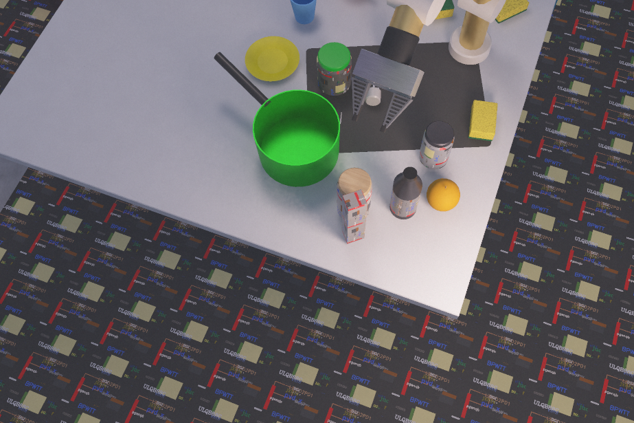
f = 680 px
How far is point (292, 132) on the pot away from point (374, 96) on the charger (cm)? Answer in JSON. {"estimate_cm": 22}
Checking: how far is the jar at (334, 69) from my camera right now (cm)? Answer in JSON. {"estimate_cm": 161}
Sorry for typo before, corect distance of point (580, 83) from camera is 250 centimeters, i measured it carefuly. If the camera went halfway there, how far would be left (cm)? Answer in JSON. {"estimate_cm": 125}
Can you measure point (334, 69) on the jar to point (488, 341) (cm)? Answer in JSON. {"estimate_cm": 104}
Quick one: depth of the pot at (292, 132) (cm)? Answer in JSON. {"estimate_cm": 164}
